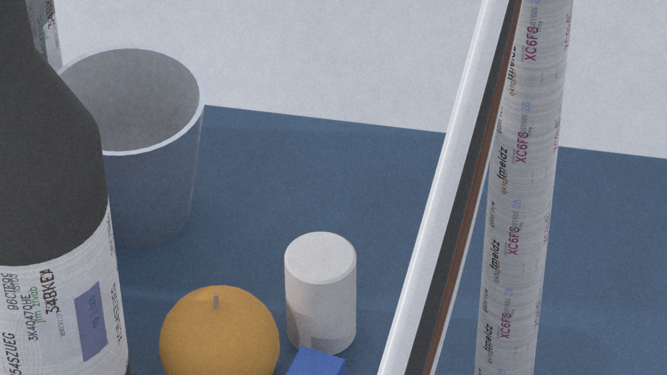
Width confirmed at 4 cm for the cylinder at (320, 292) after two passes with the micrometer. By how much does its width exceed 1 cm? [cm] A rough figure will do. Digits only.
3
